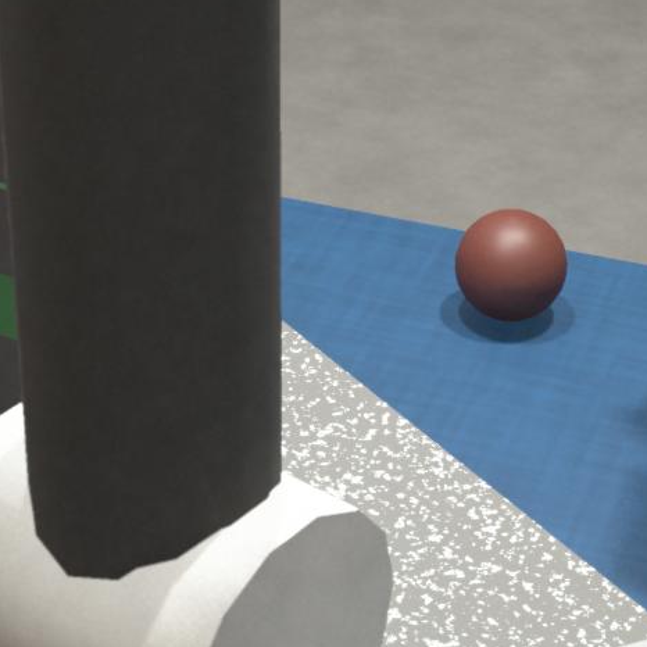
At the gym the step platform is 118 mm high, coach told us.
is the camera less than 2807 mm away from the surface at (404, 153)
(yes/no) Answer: yes
